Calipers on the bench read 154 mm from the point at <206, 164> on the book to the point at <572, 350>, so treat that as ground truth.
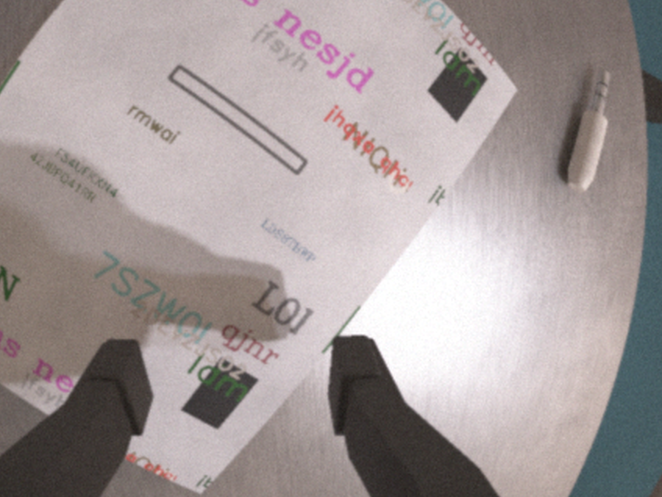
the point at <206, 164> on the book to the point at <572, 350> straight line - 154 mm.
